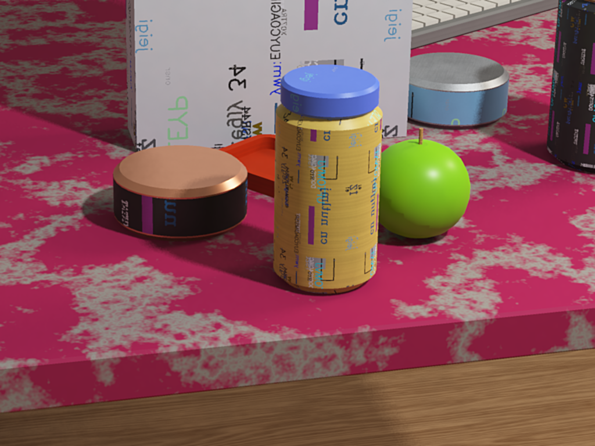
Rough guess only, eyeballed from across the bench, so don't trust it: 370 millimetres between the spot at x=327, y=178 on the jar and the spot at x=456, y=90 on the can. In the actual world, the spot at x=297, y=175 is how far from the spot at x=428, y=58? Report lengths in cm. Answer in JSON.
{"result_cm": 36.1}
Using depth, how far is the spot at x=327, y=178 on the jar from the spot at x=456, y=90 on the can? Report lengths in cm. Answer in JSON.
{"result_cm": 30.7}
